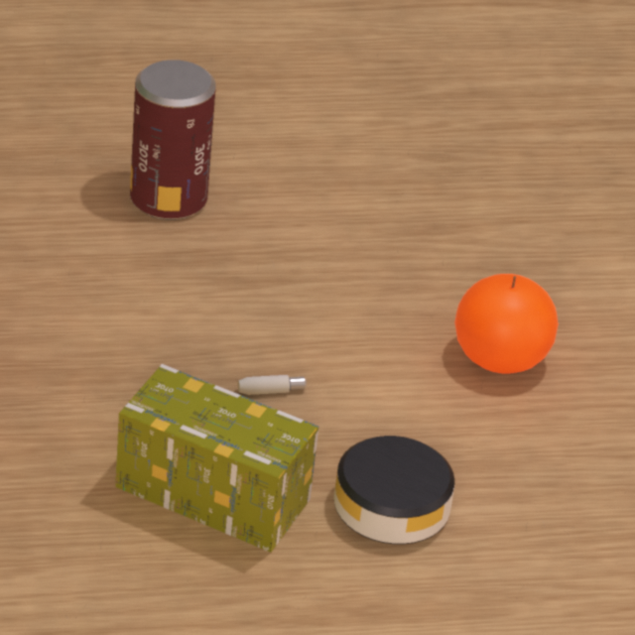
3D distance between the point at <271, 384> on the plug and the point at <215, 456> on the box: 0.16 m
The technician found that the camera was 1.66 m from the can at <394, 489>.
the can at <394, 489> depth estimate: 1.66 m
